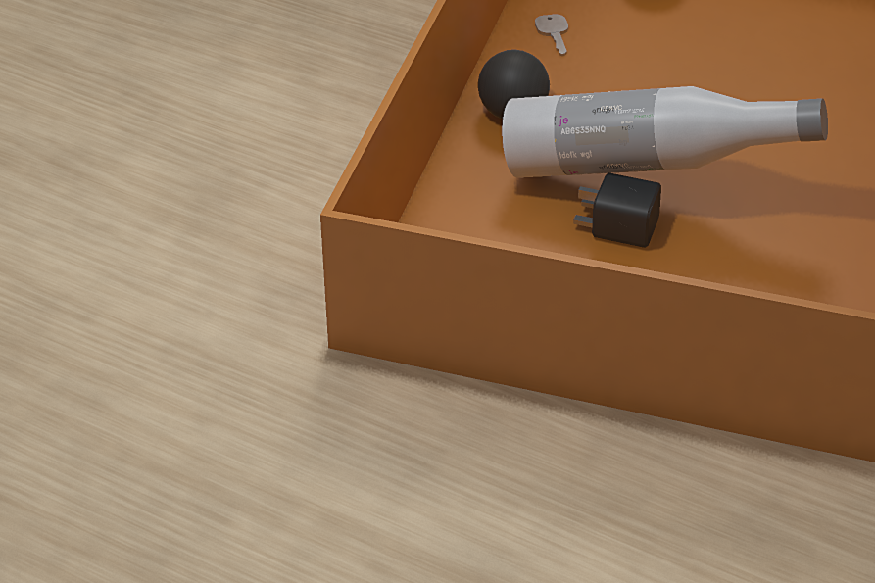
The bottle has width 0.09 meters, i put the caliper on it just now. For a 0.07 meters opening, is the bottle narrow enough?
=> No.
